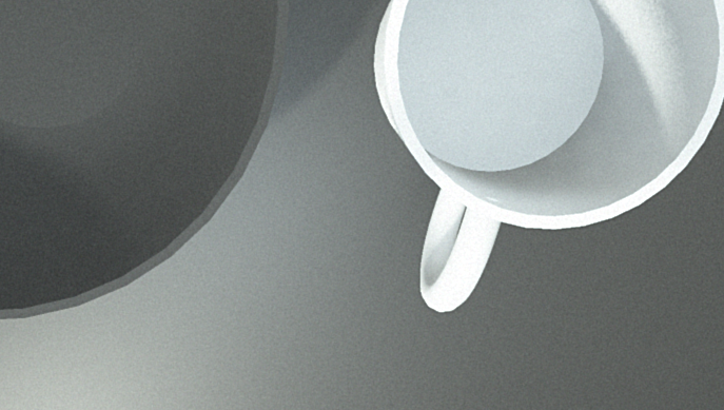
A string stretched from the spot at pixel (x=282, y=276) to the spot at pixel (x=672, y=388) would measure 15.7 centimetres.
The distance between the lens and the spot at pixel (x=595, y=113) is 24.9 centimetres.
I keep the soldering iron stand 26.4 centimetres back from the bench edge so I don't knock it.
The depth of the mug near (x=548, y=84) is 25.5 centimetres.
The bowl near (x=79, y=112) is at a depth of 25.4 centimetres.
